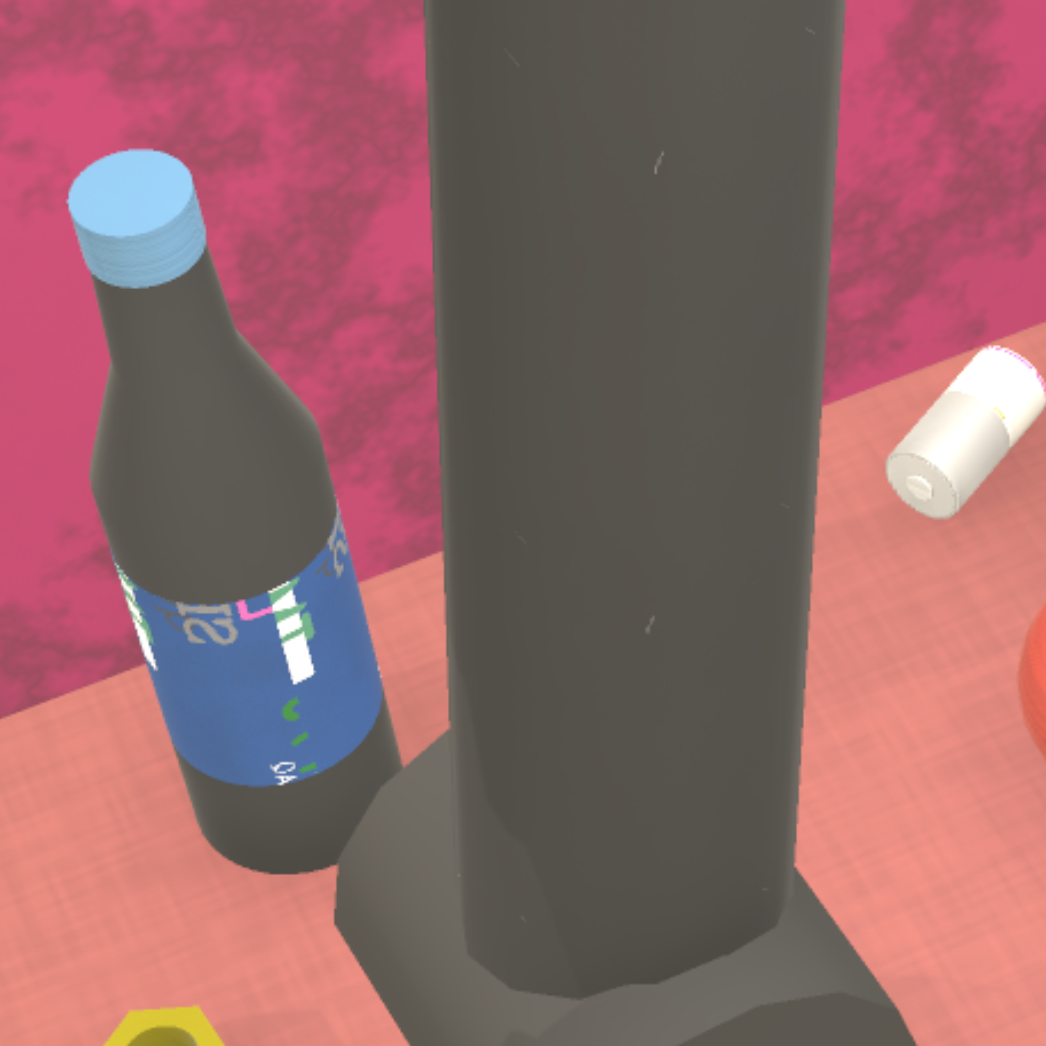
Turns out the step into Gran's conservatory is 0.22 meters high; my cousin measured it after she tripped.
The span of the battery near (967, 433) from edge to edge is 0.025 meters.
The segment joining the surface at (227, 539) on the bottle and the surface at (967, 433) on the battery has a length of 0.254 meters.
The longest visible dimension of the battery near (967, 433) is 0.056 meters.
